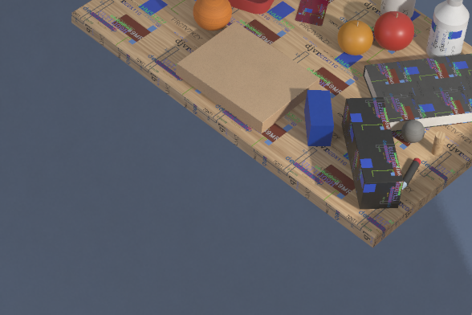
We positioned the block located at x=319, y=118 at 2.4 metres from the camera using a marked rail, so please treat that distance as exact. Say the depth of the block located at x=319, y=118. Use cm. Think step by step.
Depth = 240.0 cm (given)
Answer: 240.0 cm
